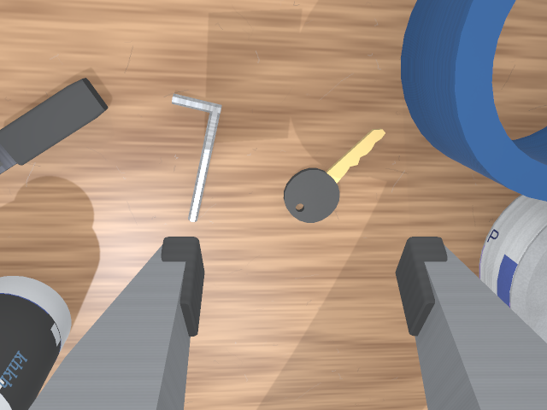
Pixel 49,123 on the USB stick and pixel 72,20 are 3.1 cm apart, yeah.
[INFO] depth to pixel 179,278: 8.8 cm
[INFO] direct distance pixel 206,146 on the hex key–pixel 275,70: 3.3 cm
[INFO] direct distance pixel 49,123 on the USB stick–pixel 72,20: 3.1 cm
